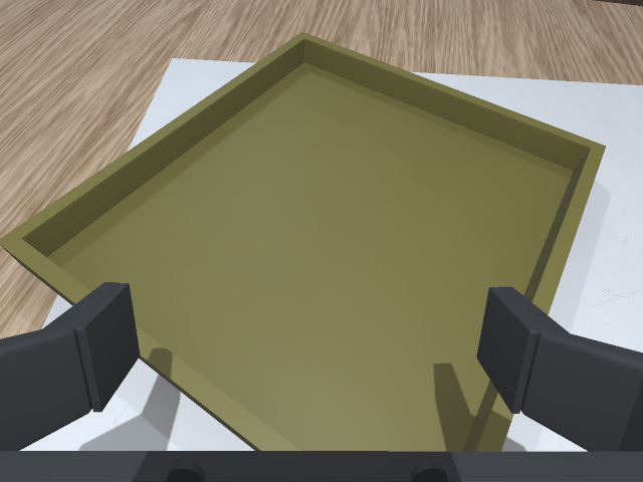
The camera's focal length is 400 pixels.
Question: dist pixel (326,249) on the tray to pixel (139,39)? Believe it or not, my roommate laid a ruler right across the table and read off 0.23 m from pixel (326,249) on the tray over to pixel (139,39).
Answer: 0.23 m

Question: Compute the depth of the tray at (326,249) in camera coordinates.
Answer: about 0.183 m

